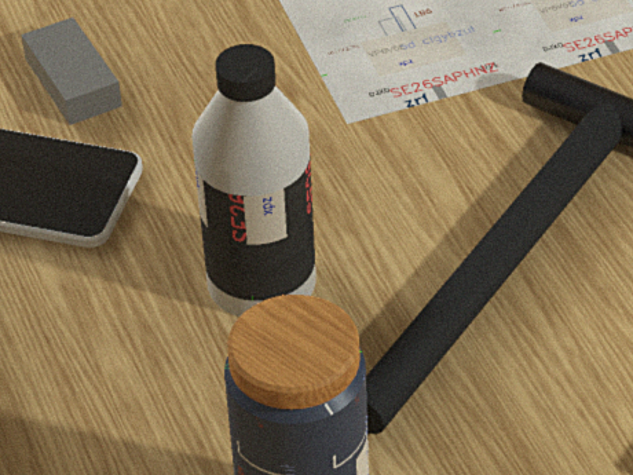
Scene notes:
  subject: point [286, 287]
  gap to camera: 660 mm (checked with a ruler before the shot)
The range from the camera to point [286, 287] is 660 mm.
